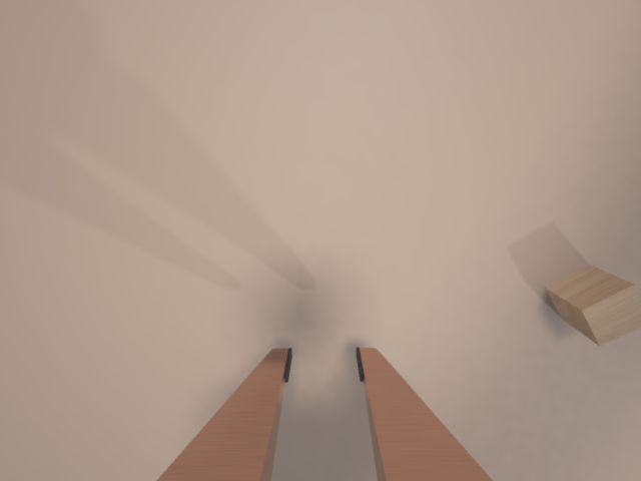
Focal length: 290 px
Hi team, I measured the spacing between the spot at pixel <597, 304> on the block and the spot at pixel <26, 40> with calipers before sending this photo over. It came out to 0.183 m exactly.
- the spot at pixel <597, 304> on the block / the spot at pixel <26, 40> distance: 0.183 m.
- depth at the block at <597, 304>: 0.085 m.
